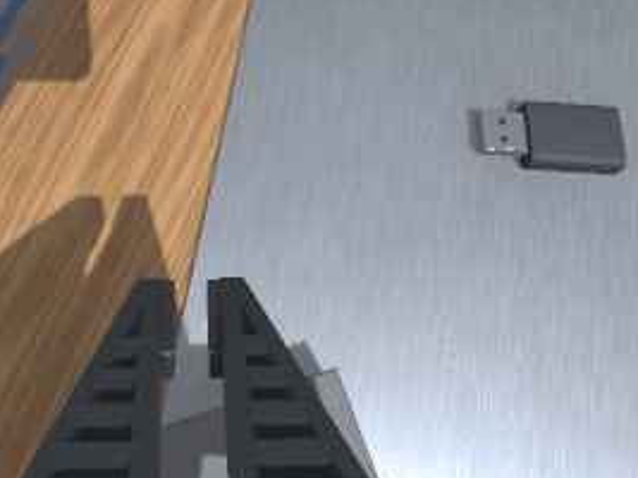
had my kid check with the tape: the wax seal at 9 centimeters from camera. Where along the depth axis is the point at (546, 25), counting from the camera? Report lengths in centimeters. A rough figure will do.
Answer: 24 centimeters
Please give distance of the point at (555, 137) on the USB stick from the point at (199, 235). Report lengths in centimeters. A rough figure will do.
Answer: 10 centimeters
